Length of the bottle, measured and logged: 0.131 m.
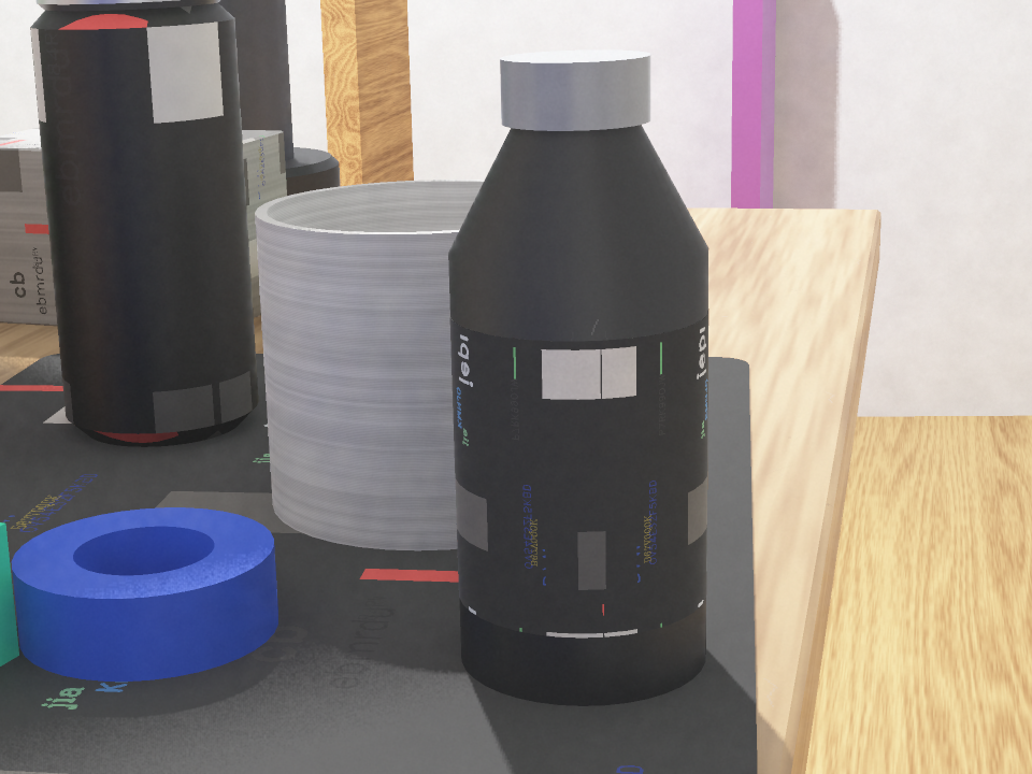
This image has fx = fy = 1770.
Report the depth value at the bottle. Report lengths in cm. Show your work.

Actual size = 13.1 cm, as given
Edge pixels: (578, 51), (578, 705)
Apparent size = 705 − 51 = 654 px
Depth = focal length × actual size / apparent size = 1770 × 13.1 / 654 = 35.5 cm
